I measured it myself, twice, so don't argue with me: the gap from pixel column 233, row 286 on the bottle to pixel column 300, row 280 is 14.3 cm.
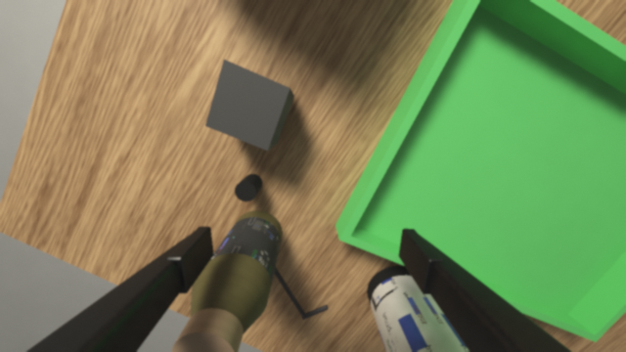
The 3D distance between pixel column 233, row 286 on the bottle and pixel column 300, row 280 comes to 14.3 cm.
